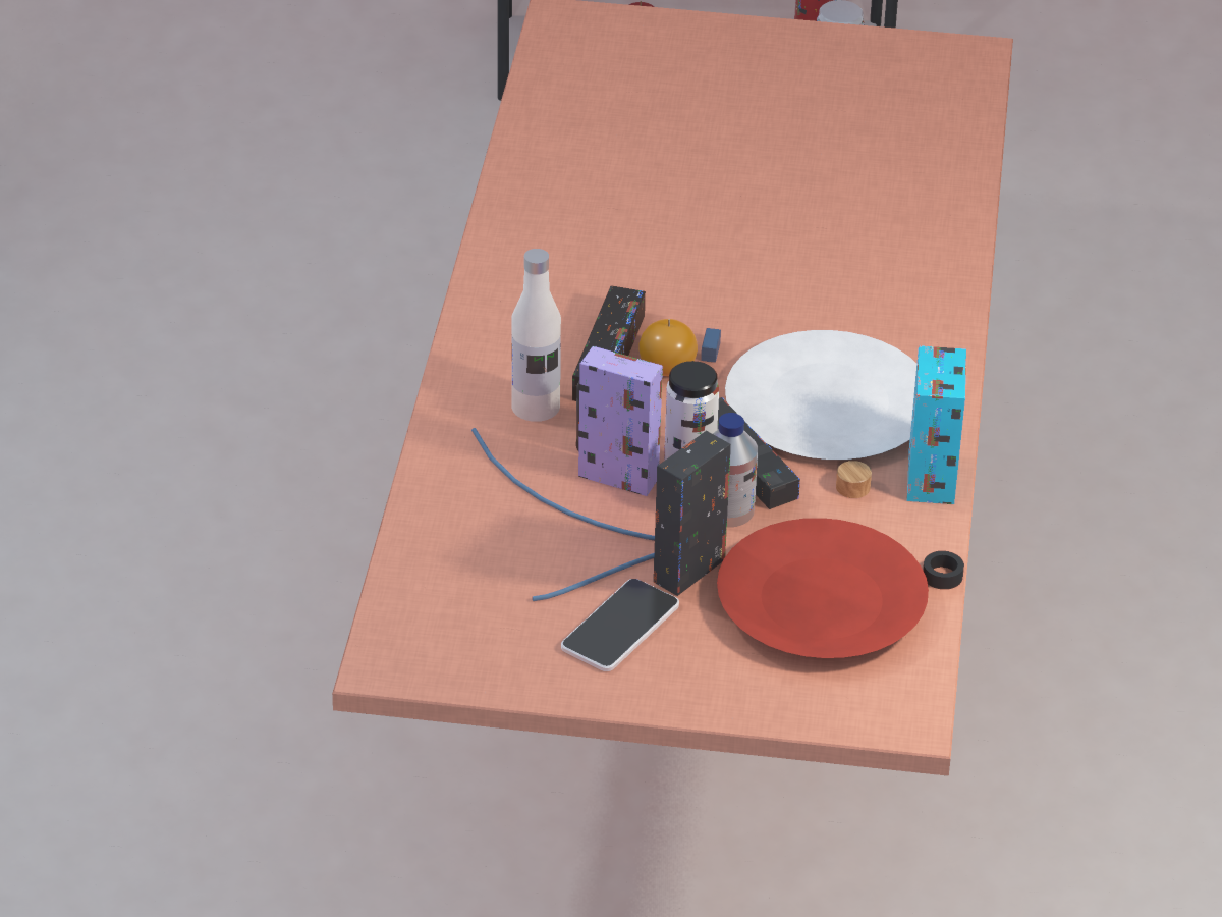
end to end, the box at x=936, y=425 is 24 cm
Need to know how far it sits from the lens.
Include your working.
Real span: about 24.0 cm (as stated)
Endpoints: (929, 503), (944, 347)
Apparent span = sqrt((944 - 929)^2 + (503 - 347)^2) = 157 px
Focal length: about 3560 px
Distance = focal length * real span / apparent span = 3560 * 24.0 / 157 = 544.2 cm
